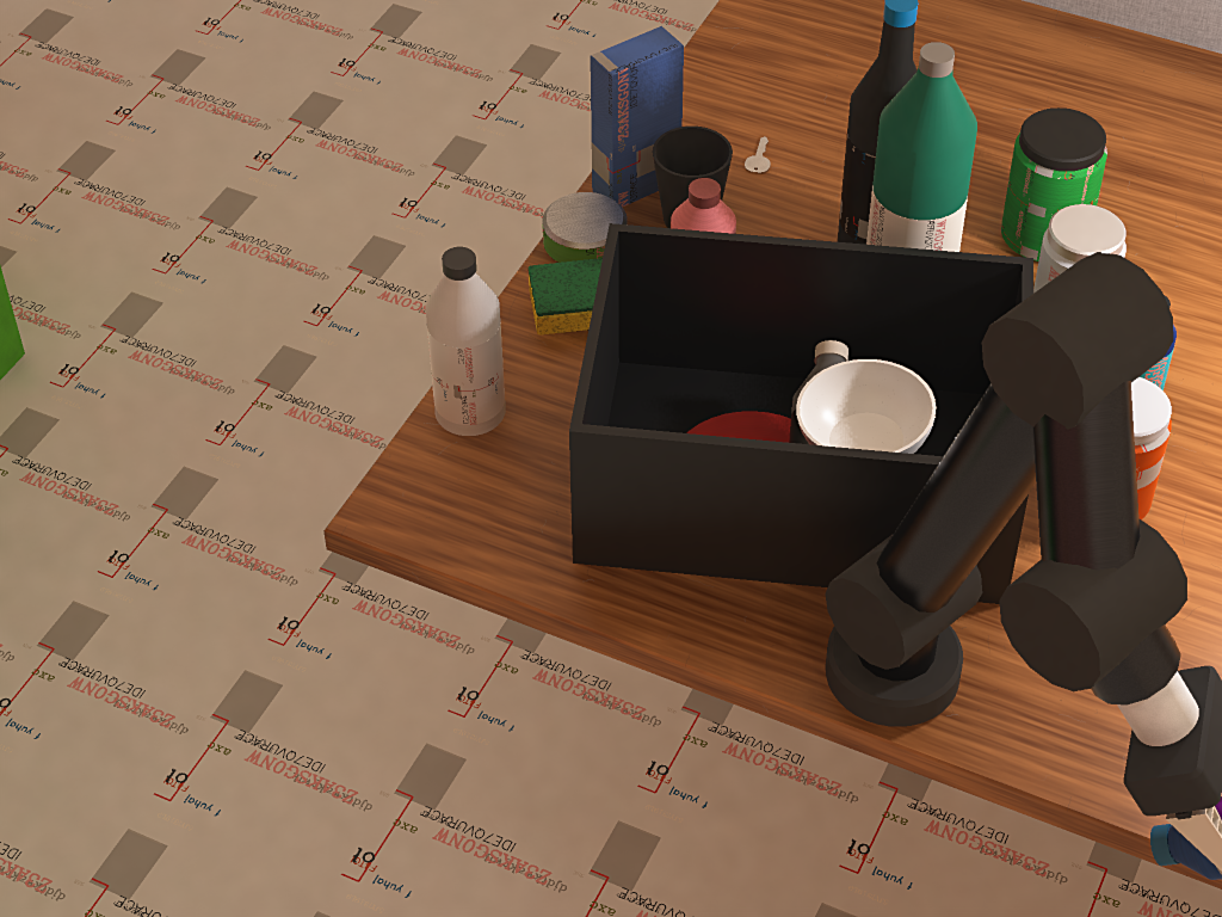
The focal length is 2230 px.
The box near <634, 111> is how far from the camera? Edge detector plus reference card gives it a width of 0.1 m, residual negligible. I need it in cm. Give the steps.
True size = 10.0 cm (as stated)
Opposite edges: (591, 116), (682, 116)
Size in pixels = 682 - 591 = 91 px
Distance = focal length × true size / size in pixels = 2230 × 10.0 / 91 = 245.1 cm
